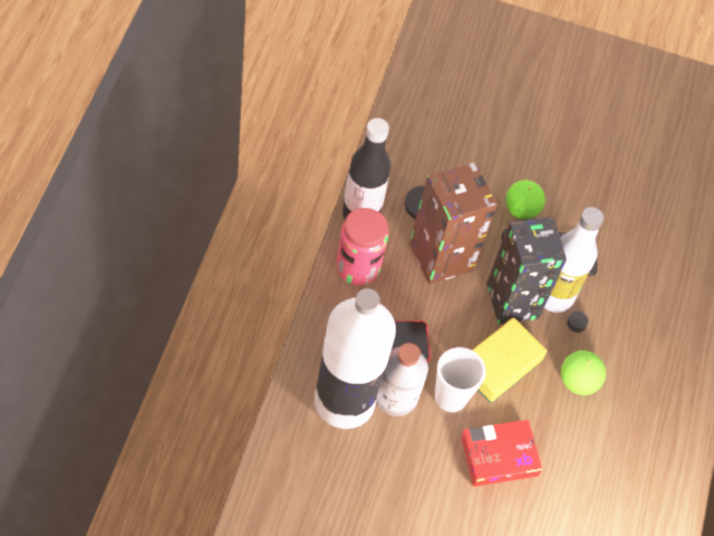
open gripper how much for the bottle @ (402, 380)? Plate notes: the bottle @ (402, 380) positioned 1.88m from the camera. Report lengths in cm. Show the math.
Depth: about 188.0 cm, as given
Opposite edges: (384, 374), (422, 385)
Span in the image = sqrt((422 - 384)^2 + (385 - 374)^2) = 40 px
Focal length: about 1360 px
Actual span = depth * span in the image / focal length = 188.0 * 40 / 1360 = 5.5 cm
